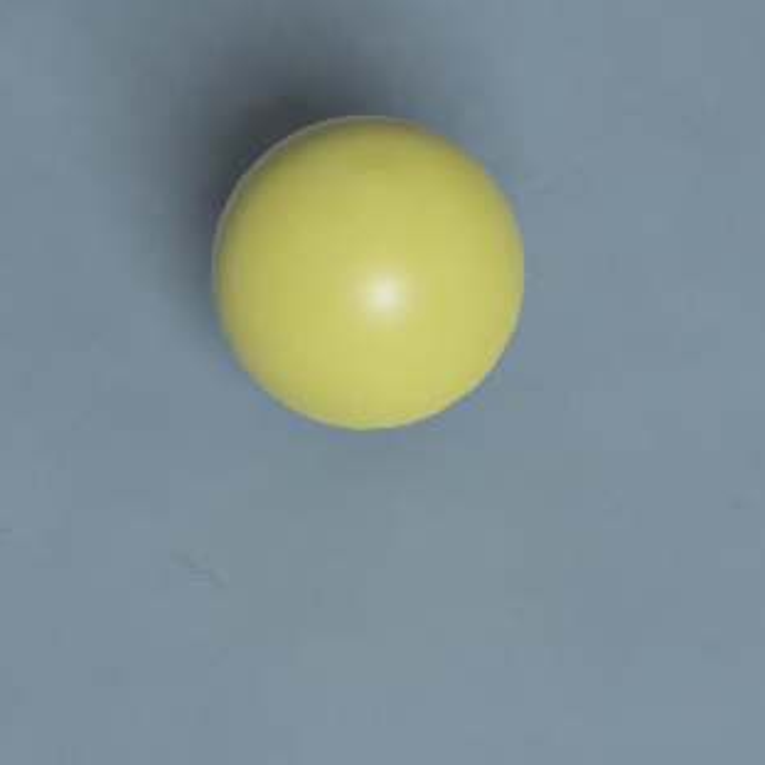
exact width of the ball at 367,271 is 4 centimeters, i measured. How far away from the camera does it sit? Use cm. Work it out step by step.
Actual size = 4.0 cm (given)
Endpoints: (212, 271), (522, 271)
Size in the image = 522 - 212 = 310 px
Focal length ≈ 6160 px
Distance = focal length * actual size / size in the image = 6160 * 4.0 / 310 = 79.5 cm
